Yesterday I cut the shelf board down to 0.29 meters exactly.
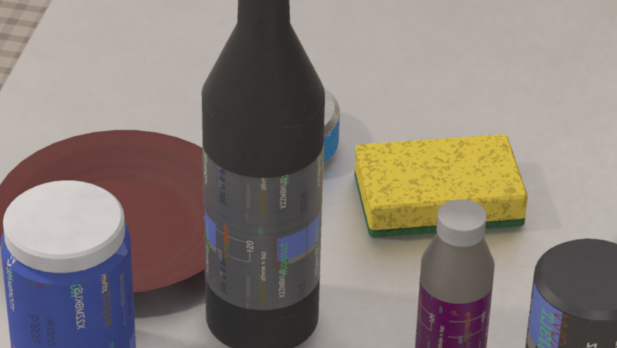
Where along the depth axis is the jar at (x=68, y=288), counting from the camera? ~1.24 meters
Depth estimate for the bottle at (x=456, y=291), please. ~1.26 meters
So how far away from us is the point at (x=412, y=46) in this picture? ~1.61 meters
